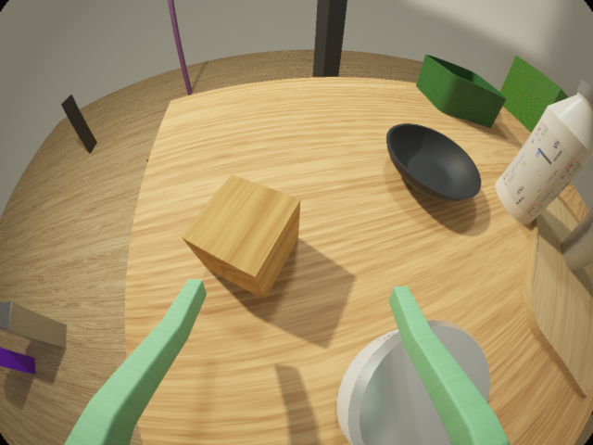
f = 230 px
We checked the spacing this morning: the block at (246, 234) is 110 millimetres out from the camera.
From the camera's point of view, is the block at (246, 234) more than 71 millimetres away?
Yes
